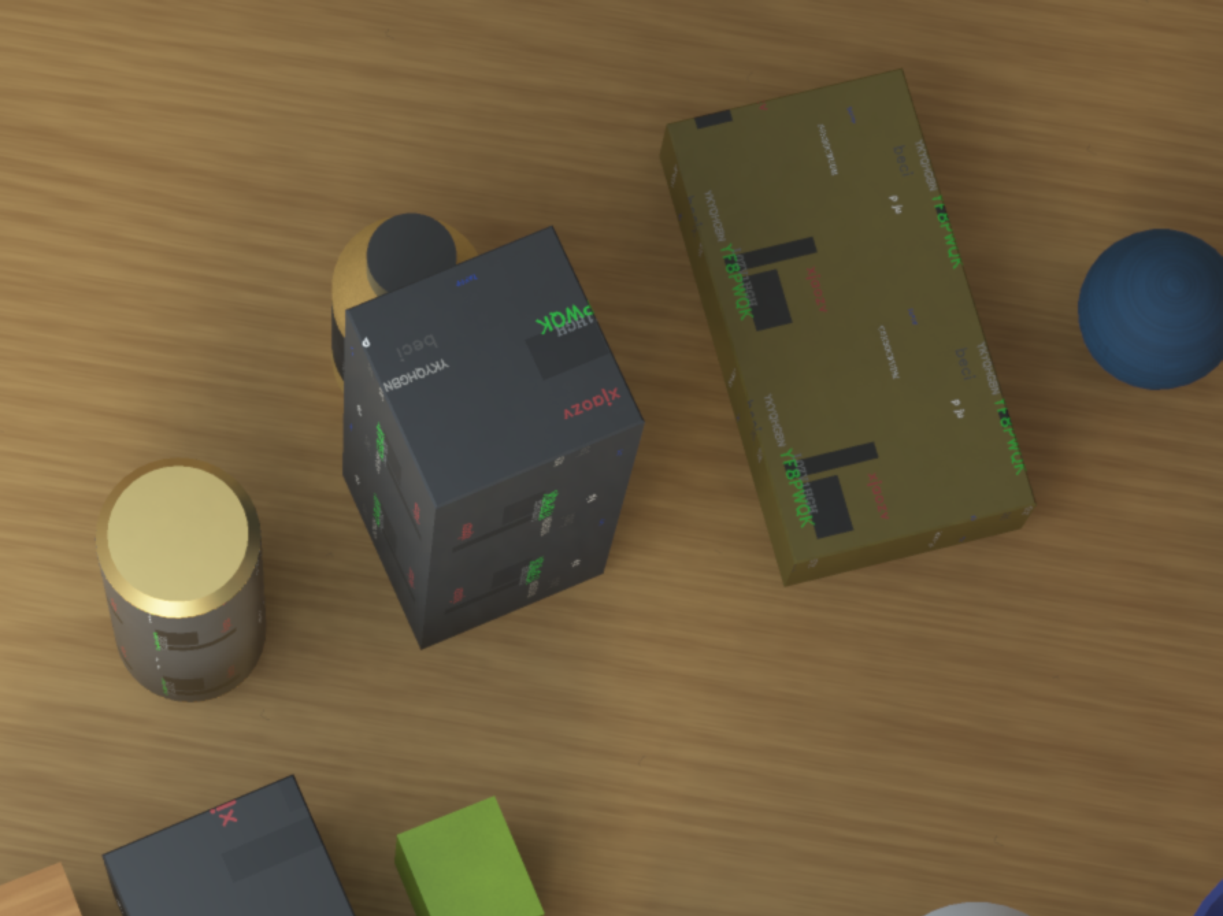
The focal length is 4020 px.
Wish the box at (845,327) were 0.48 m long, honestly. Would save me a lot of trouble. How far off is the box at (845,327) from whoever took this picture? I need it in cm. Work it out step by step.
Actual size: about 17.0 cm
Opposite edges: (780, 98), (912, 554)
Size in the image = sqrt((912 - 780)^2 + (554 - 98)^2) = 475 px
Distance from the camera = focal length * actual size / size in the image = 4020 * 17.0 / 475 = 143.9 cm
